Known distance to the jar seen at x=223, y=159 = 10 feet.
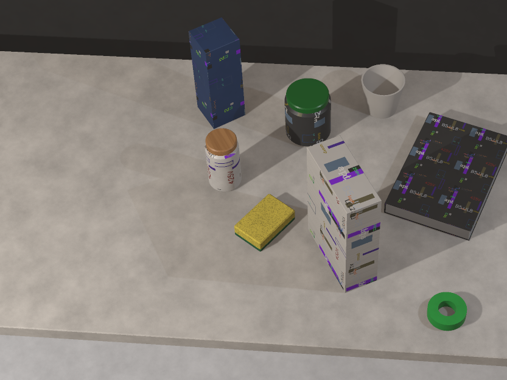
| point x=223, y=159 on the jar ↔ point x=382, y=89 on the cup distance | 2 feet |
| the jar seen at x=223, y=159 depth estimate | 10 feet |
